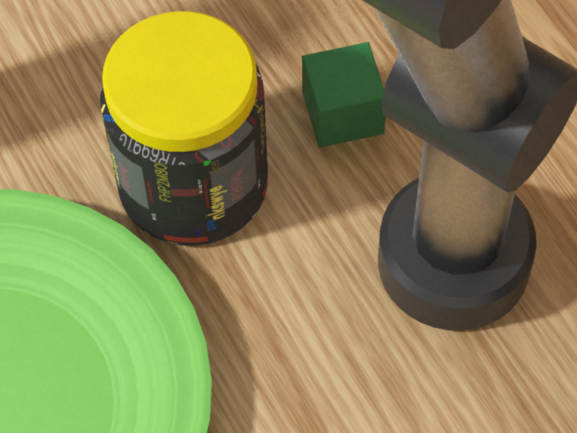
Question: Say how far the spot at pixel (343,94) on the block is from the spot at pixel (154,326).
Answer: around 6.4 inches

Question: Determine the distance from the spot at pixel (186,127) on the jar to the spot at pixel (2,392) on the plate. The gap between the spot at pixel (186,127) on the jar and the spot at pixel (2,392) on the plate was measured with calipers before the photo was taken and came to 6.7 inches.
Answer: 6.7 inches

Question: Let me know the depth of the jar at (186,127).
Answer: around 30.7 inches

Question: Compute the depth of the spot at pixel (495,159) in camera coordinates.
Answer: around 27.4 inches

